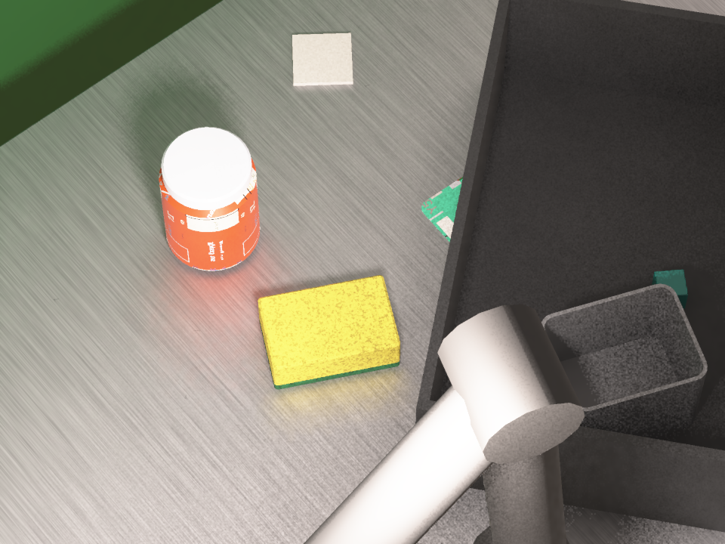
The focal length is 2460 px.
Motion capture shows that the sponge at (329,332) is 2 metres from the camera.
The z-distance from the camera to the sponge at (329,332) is 2 metres.
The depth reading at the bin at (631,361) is 2 metres.
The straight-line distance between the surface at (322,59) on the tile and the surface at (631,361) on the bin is 0.4 metres.
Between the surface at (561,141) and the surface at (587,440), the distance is 0.4 metres.
